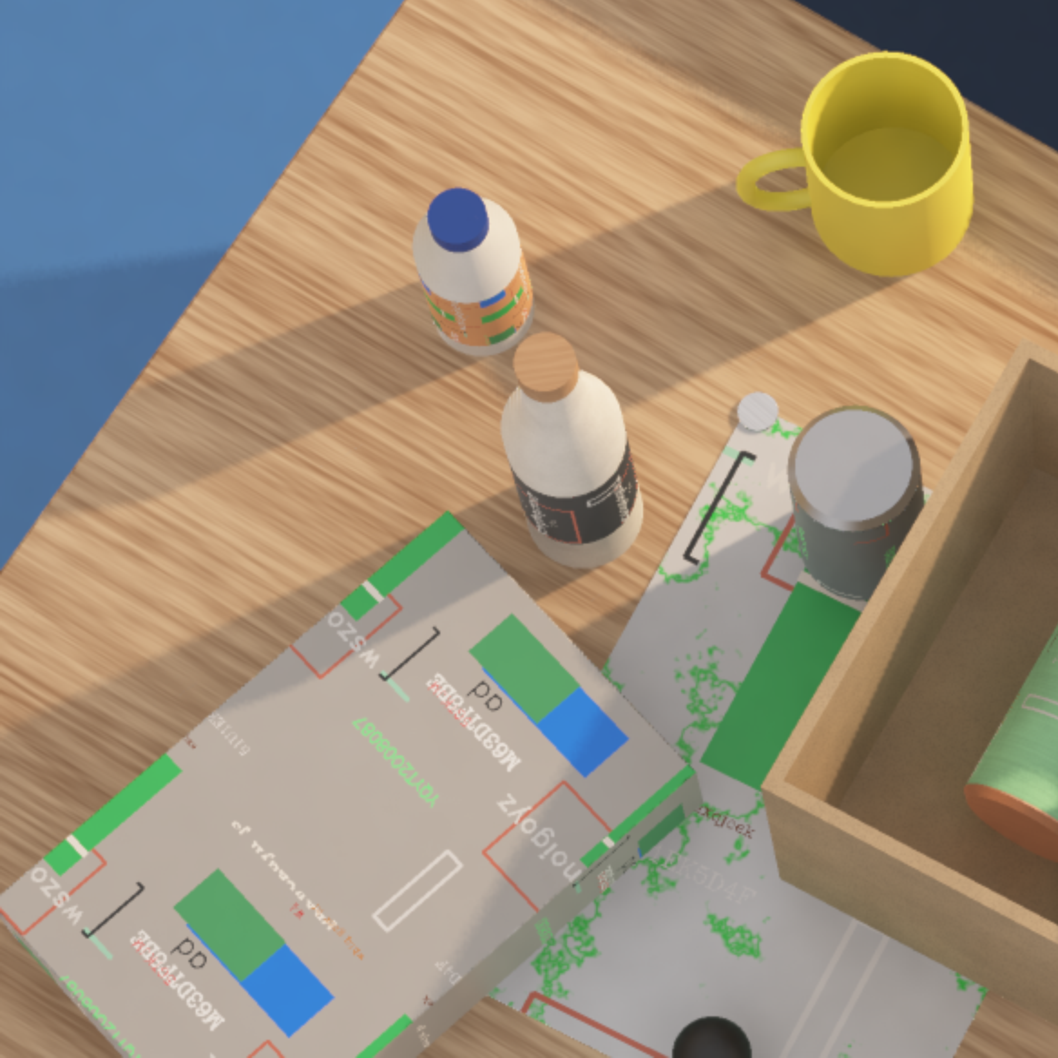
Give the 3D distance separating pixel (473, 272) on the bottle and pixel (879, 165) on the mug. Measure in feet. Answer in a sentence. My estimate is 0.8 feet.
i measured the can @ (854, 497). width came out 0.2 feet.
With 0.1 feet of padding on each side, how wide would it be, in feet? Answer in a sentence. That would be 0.4 feet.
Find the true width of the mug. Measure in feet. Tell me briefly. 0.3 feet
